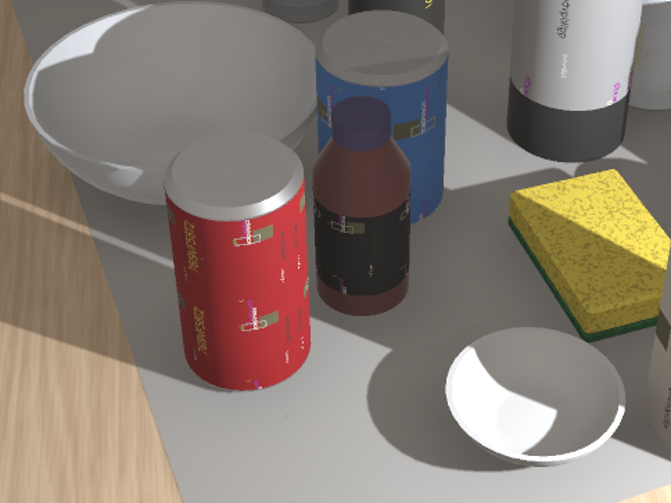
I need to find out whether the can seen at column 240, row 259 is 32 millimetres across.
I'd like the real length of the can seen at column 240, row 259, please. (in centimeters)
~13.3 cm
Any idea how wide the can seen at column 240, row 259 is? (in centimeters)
~6.4 cm
